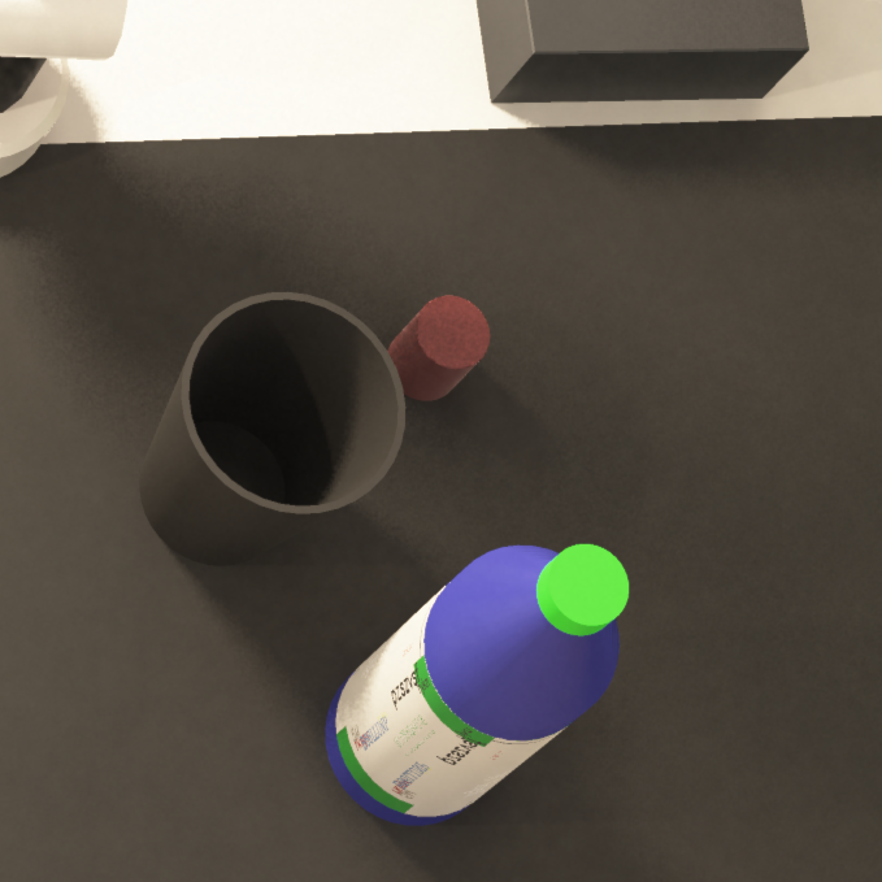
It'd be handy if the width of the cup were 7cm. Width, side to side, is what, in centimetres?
About 8cm.

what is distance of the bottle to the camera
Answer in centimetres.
About 201cm.

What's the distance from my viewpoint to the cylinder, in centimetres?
About 218cm.

